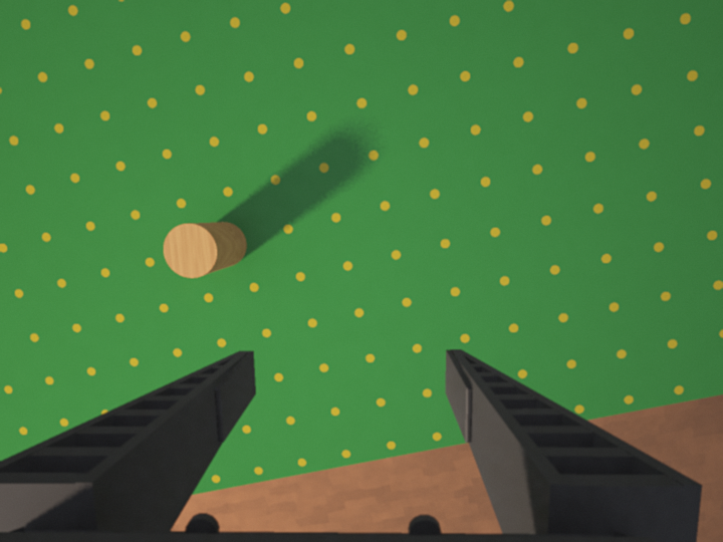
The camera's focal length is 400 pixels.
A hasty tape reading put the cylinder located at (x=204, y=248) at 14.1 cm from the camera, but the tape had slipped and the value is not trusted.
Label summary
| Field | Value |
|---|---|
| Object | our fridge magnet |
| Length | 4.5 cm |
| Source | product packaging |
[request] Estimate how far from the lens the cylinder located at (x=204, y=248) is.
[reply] Around 25.4 cm.
